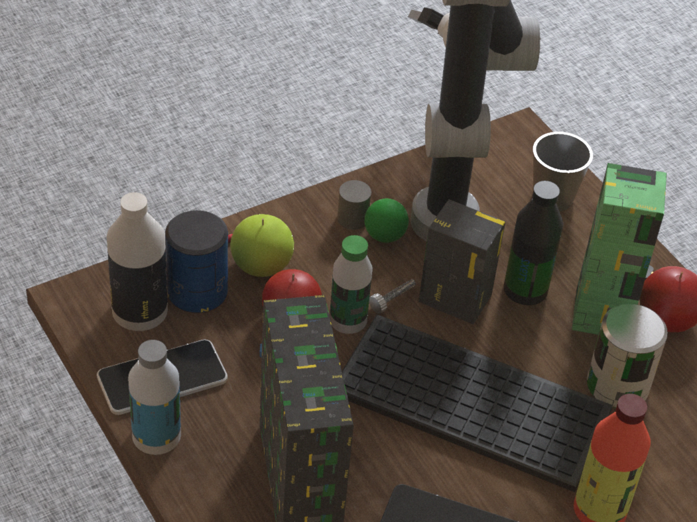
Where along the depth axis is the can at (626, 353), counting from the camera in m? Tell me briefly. The can at (626, 353) has a depth from the camera of 1.76m.
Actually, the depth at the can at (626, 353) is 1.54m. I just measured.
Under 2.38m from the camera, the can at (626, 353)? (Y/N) Y
